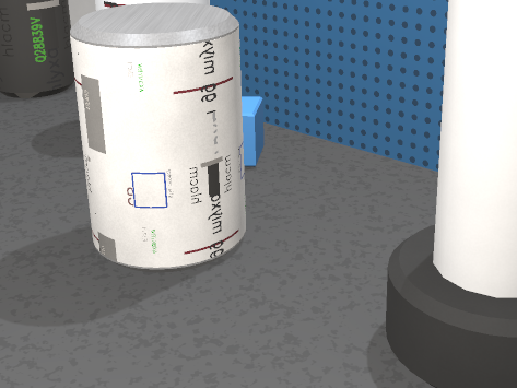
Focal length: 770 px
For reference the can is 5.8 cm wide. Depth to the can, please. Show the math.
Physical span ≈ 5.8 cm (as stated)
Endpoints: (82, 140), (241, 133)
Apparent span = √((241 − 82)² + (140 − 133)²) = 159 px
Distance = focal length × physical span ÷ apparent span = 770 × 5.8 ÷ 159 = 28.1 cm
